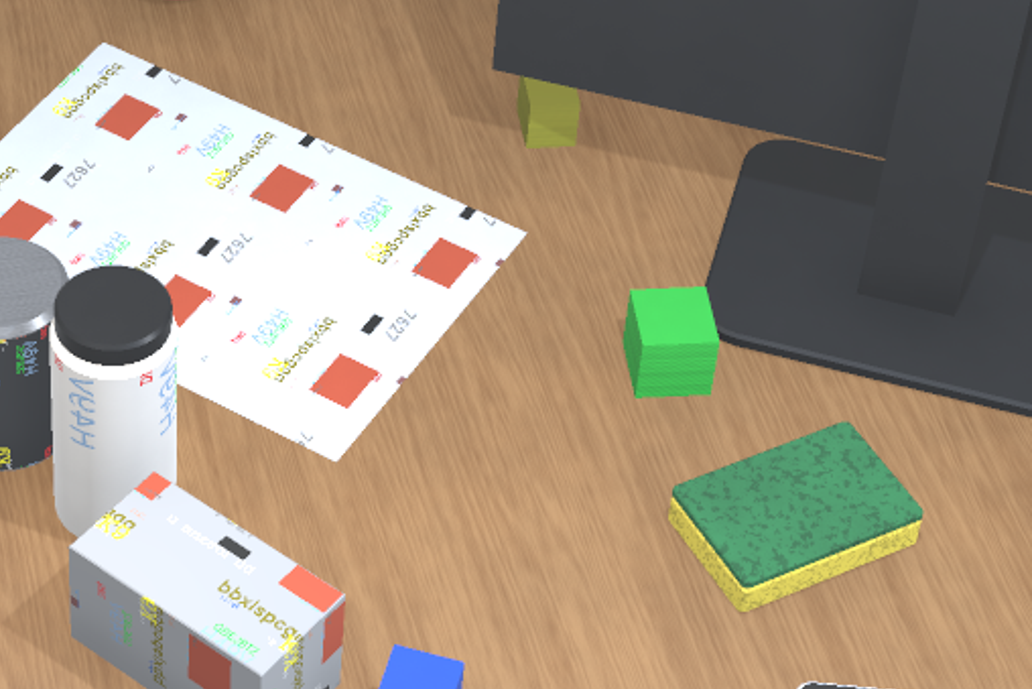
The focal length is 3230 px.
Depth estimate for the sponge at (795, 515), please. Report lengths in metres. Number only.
1.67

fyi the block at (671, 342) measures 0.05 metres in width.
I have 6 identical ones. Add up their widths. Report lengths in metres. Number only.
0.3

